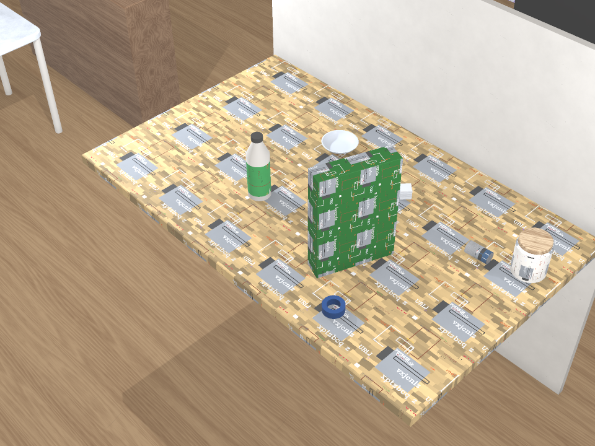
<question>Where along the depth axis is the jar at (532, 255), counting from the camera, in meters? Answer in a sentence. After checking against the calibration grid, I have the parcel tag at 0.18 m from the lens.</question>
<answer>The jar at (532, 255) sits about 1.92 m away.</answer>
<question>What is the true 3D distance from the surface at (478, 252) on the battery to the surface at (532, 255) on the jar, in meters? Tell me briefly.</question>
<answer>Roughly 0.14 m in a straight line.</answer>
